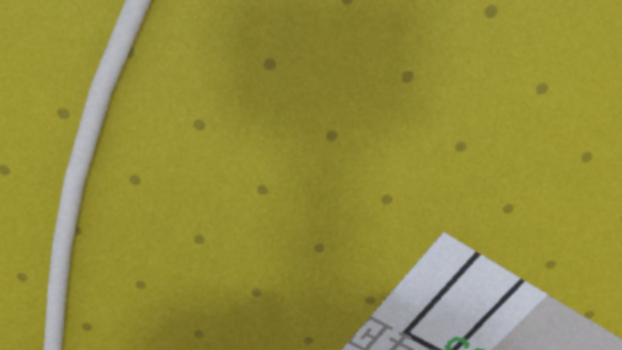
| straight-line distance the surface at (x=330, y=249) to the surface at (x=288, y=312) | 0.9 inches. |
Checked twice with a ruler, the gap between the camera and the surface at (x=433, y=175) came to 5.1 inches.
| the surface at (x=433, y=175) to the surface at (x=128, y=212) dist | 3 inches. |
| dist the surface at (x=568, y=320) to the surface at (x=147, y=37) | 5.3 inches. |
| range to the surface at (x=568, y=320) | 5.8 inches. |
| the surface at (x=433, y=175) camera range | 5.1 inches. |
